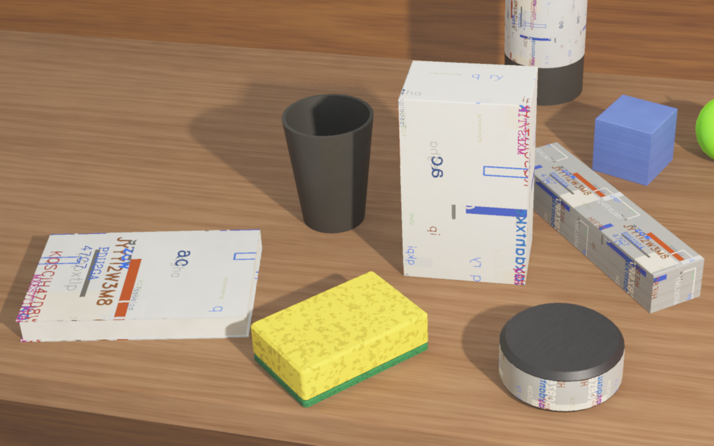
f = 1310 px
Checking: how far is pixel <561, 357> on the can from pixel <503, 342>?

4.2 centimetres

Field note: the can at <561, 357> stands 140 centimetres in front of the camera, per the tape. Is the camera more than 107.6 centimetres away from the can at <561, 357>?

yes

